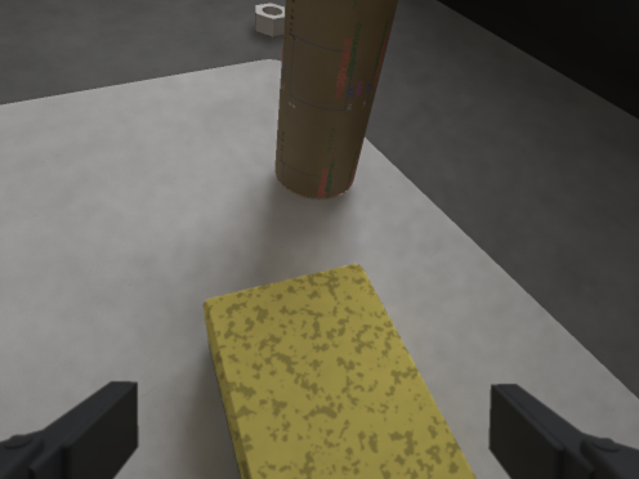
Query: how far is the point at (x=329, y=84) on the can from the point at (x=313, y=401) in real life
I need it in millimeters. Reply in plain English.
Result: Between the point at (x=329, y=84) on the can and the point at (x=313, y=401), the distance is 145mm.
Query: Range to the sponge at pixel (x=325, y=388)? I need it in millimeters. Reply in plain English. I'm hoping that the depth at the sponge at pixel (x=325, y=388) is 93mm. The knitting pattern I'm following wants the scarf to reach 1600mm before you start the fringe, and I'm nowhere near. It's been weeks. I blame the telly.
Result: In camera coordinates, the sponge at pixel (x=325, y=388) has a depth of 156mm.
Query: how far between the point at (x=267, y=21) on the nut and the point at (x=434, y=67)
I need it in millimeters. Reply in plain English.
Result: The point at (x=267, y=21) on the nut and the point at (x=434, y=67) are 169mm apart.
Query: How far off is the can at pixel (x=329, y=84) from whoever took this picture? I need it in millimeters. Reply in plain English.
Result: The can at pixel (x=329, y=84) sits 208mm from the camera.
